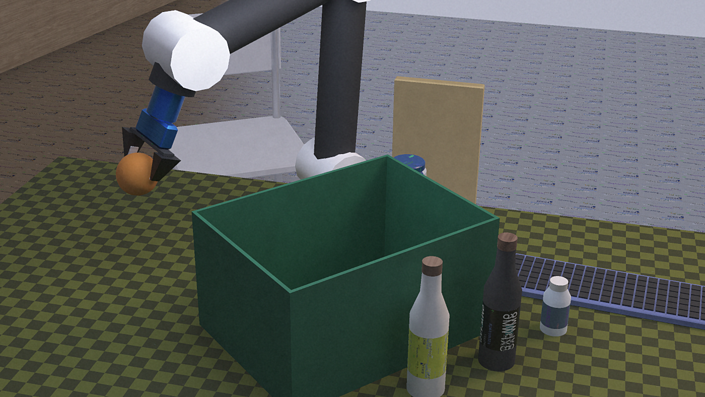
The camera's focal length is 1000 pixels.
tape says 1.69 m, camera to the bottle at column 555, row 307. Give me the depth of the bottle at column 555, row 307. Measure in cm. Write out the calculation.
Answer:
Depth = 169.0 cm (given)
There's nothing to calculate: the depth is 169.0 cm.
